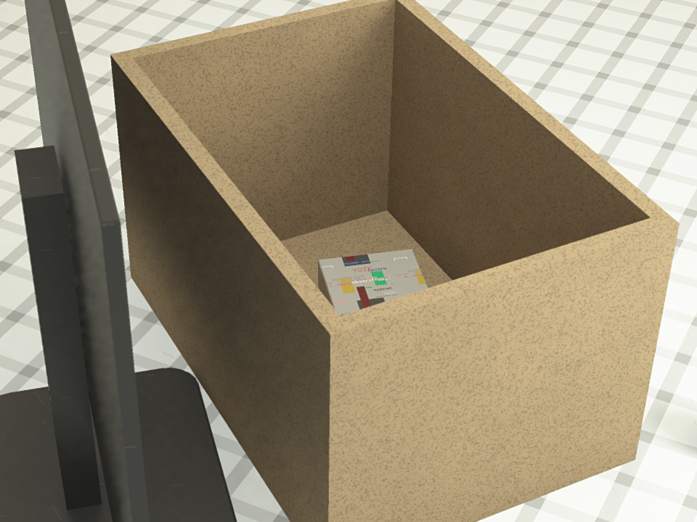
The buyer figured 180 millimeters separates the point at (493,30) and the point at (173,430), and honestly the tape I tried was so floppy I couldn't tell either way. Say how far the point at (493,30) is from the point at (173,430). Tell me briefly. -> My estimate is 725 millimeters.
